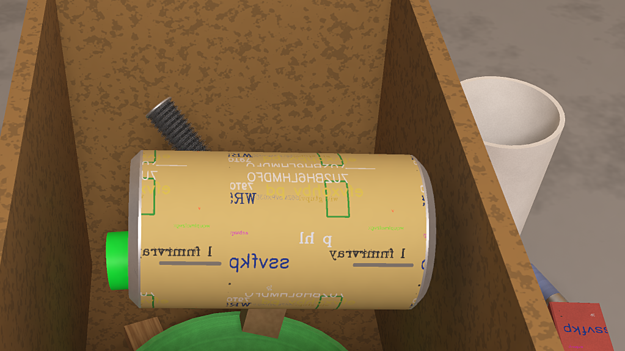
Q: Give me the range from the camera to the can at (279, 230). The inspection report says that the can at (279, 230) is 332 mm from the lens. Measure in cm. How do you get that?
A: Distance from the camera = 33.2 cm, as given
So the depth is 33.2 cm.
